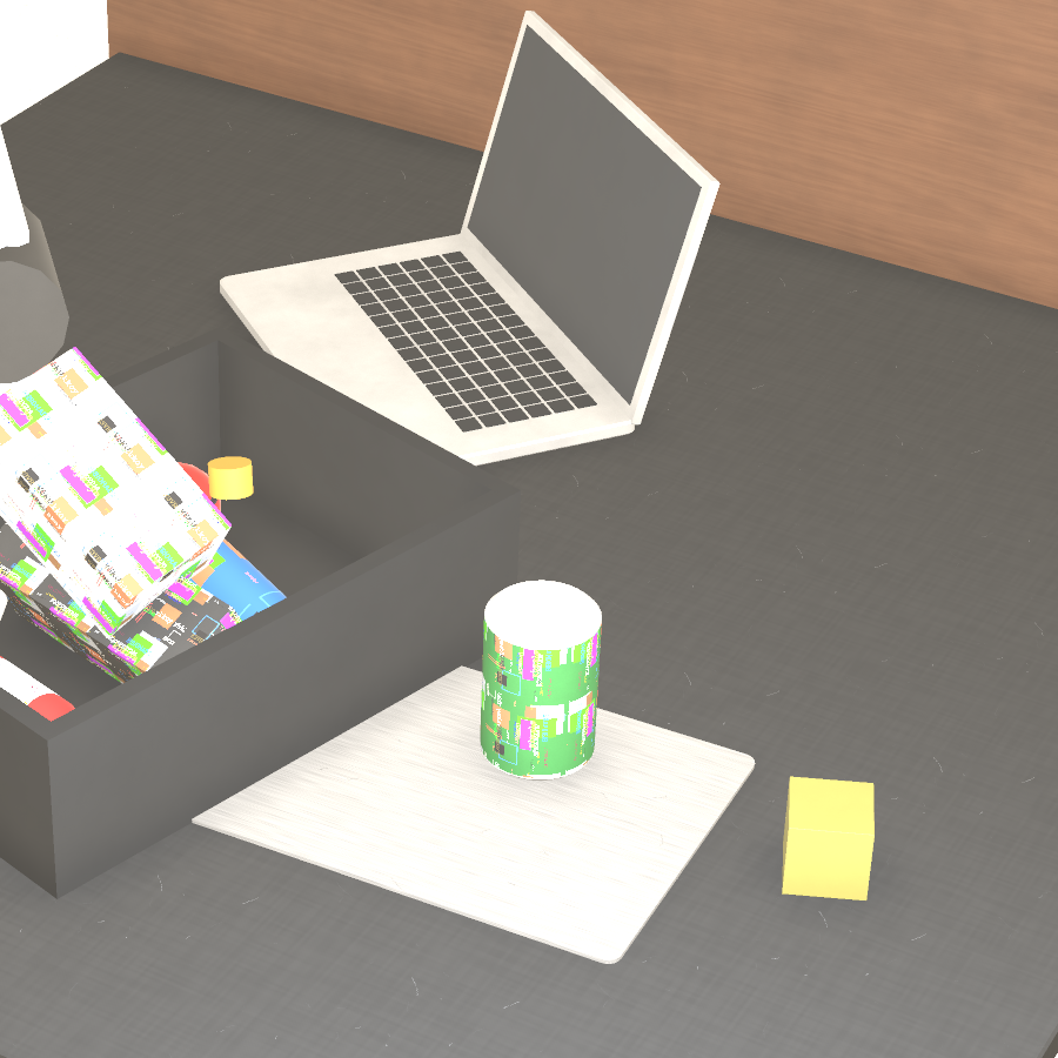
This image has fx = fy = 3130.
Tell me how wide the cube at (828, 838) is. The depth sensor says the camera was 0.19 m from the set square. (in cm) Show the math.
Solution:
Depth ≈ 189.0 cm
Edges: (785, 834), (872, 842)
Apparent span = √((872 - 785)² + (842 - 834)²) = 87 px
Real span = depth · apparent span / focal length = 189.0 · 87 / 3130 = 5.3 cm
